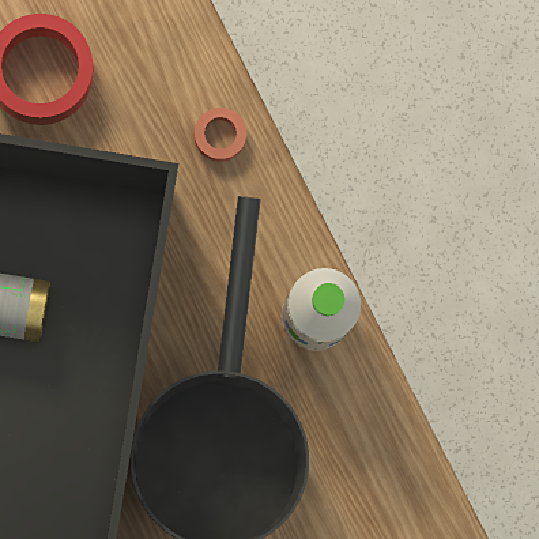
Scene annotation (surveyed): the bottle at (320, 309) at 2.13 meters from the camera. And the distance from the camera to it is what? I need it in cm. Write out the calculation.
Distance = 213.0 cm (from the question)
Answer: 213.0 cm
